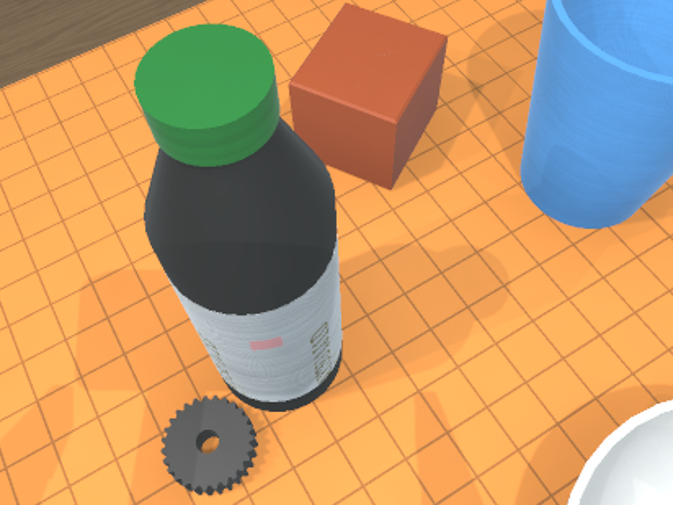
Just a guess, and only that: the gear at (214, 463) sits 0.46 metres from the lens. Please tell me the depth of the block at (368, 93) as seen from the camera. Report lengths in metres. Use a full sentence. The block at (368, 93) sits 0.289 metres from the camera.
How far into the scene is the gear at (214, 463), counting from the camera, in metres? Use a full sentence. The distance between the lens and the gear at (214, 463) is 0.257 metres.
